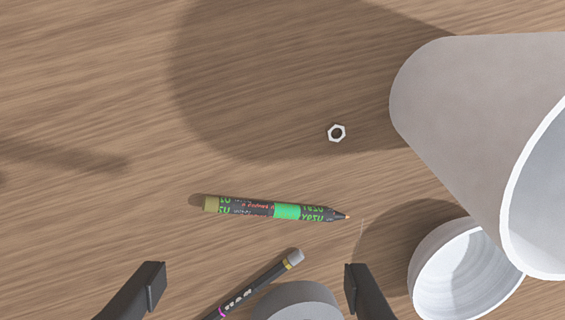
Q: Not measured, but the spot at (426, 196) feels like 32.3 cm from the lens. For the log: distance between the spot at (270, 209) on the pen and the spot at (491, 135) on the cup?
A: 12.2 cm
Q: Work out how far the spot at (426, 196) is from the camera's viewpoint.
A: 23.6 cm
